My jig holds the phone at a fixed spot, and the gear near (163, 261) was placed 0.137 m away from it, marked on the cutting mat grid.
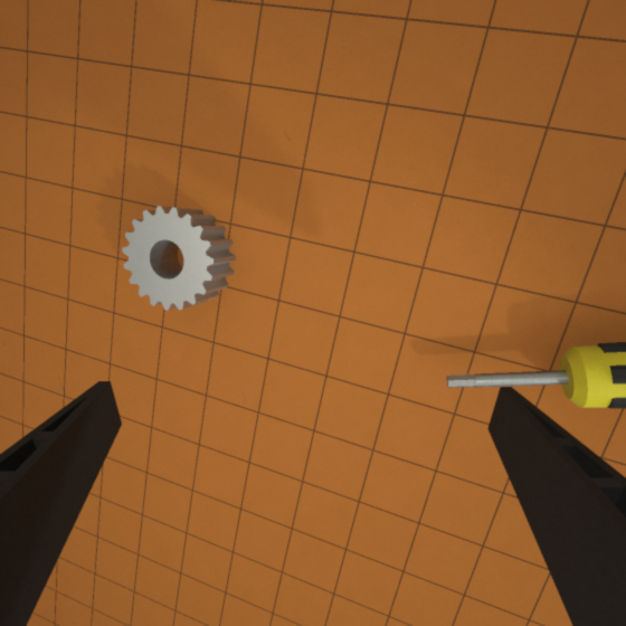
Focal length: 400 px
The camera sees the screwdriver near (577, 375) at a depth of 0.105 m.
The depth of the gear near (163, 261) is 0.137 m.
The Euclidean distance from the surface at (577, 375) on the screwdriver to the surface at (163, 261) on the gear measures 0.129 m.
